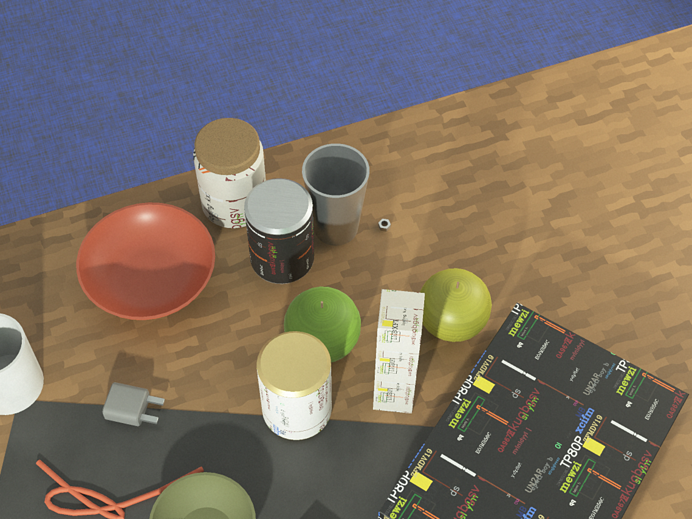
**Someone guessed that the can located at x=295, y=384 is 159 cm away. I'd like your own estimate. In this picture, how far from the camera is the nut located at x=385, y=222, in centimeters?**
139.4 cm

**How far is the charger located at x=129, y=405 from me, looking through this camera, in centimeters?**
124.2 cm

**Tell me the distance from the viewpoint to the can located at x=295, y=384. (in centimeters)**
116 cm

